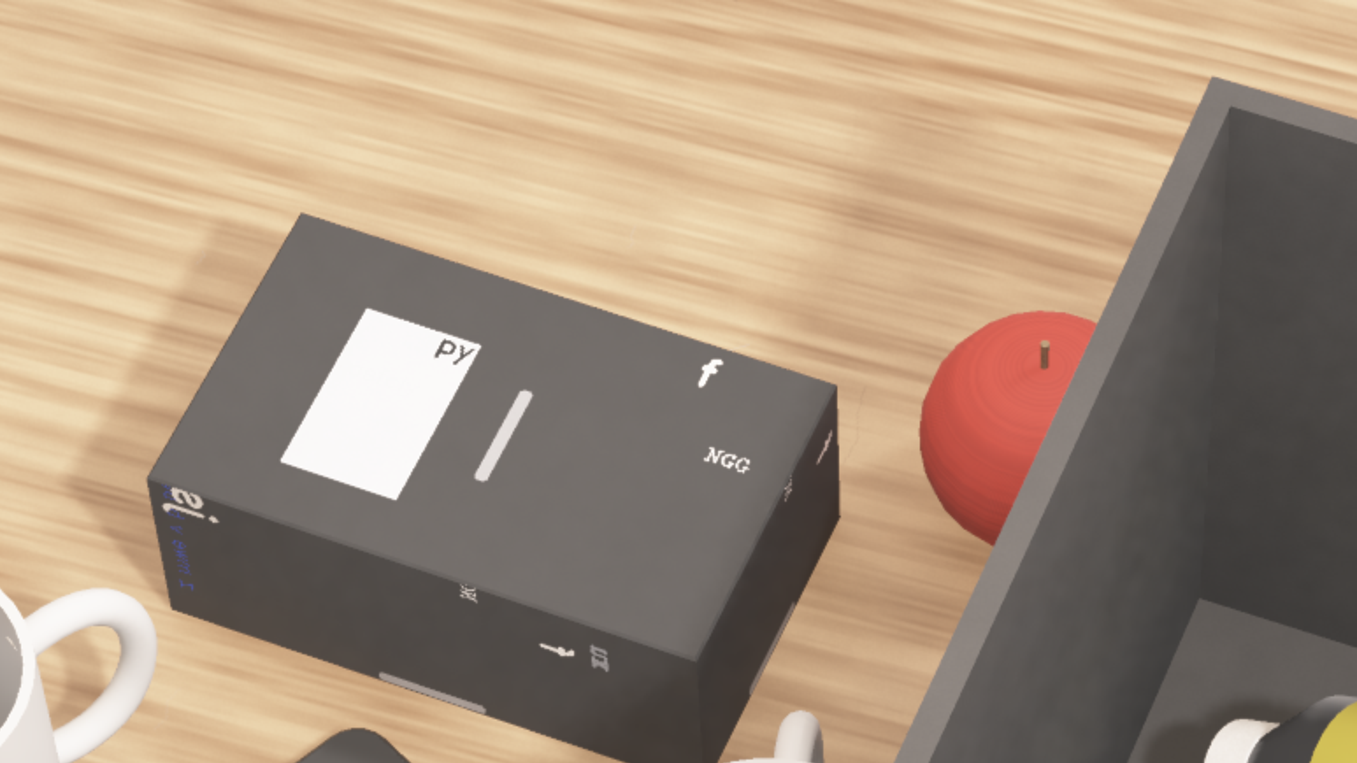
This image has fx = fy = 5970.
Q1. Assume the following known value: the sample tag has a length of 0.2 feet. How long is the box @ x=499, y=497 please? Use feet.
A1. 0.6

